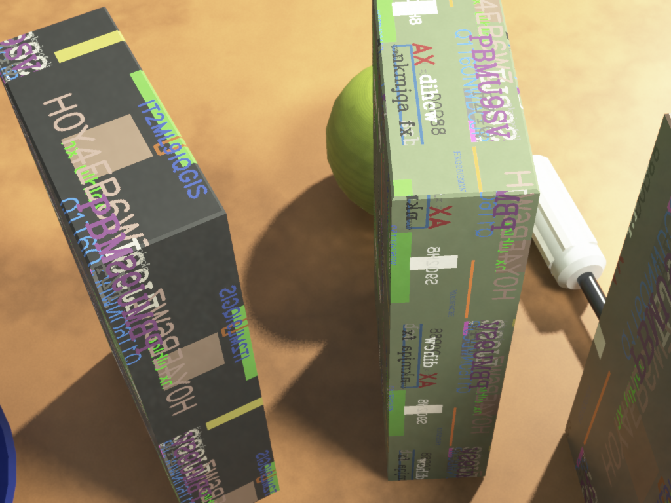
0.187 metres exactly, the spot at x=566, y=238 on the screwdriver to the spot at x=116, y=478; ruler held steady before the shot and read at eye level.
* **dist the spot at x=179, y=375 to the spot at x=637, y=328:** 0.122 metres
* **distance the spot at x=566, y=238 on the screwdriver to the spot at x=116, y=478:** 0.187 metres
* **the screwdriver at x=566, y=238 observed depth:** 0.387 metres
